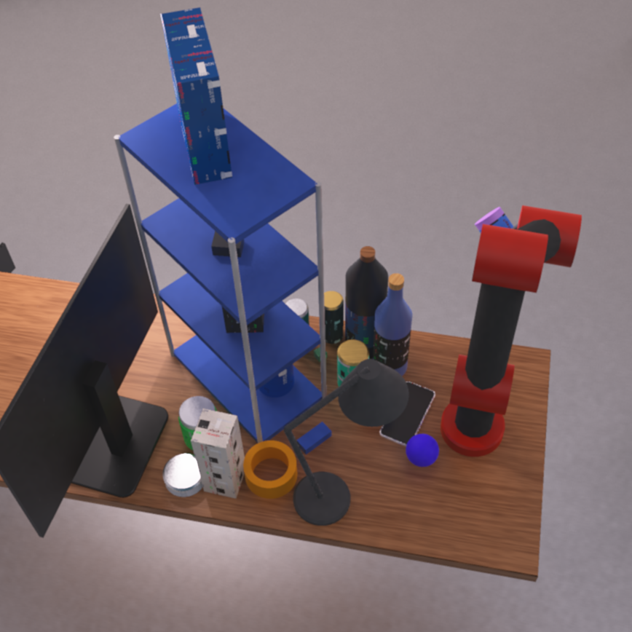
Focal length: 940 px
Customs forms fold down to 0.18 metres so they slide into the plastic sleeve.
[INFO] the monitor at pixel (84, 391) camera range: 1.74 metres
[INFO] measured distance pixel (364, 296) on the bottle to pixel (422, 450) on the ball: 0.33 metres
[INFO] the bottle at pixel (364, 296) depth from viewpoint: 1.9 metres
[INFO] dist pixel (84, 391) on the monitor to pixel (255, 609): 1.03 metres
